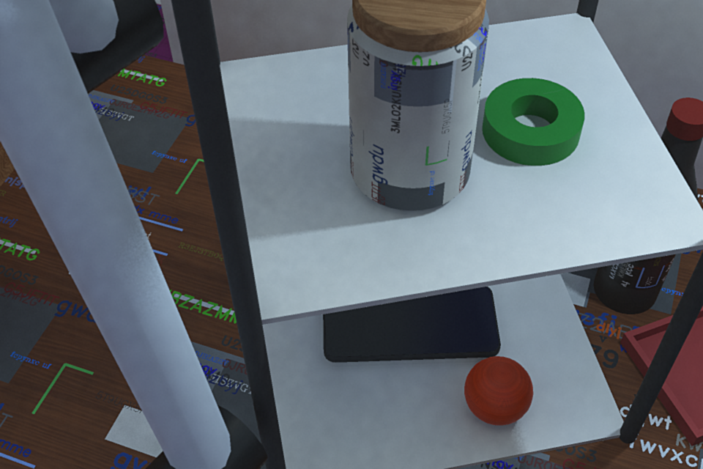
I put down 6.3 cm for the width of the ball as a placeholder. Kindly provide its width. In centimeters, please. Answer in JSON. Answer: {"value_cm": 5.6}
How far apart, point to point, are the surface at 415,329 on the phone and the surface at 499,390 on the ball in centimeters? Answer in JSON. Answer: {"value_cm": 11.8}
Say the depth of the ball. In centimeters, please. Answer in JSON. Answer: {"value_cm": 73.2}
